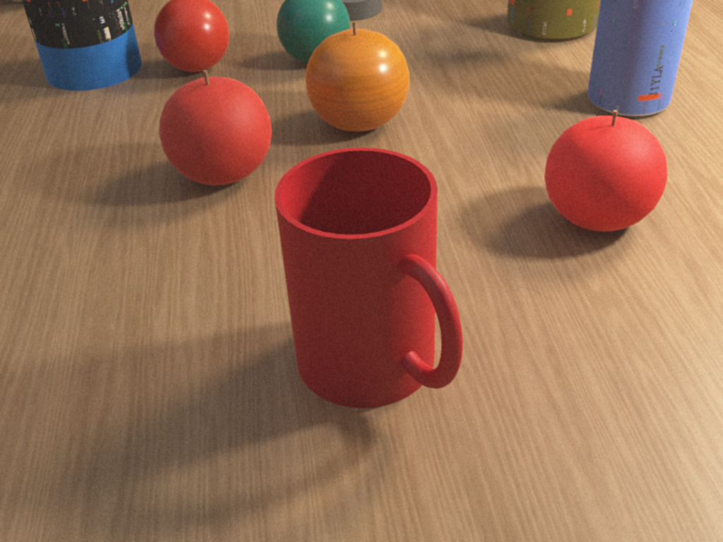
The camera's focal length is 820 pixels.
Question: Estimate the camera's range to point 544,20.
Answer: roughly 29.5 in

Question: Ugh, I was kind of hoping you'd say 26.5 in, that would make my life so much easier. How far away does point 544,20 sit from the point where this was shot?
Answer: roughly 29.5 in

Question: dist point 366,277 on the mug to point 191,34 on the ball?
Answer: roughly 16.5 in

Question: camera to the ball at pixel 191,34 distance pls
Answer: roughly 27.7 in

